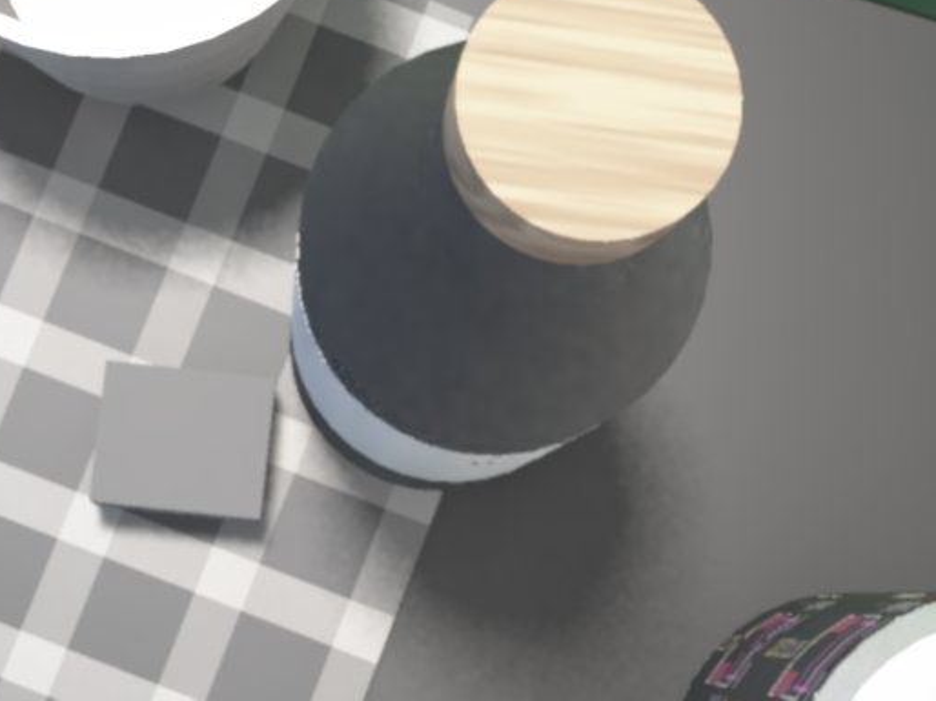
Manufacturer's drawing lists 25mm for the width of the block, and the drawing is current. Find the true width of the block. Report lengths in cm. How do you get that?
Physical span: about 2.5 cm (as stated)
So the width is 2.5 cm.
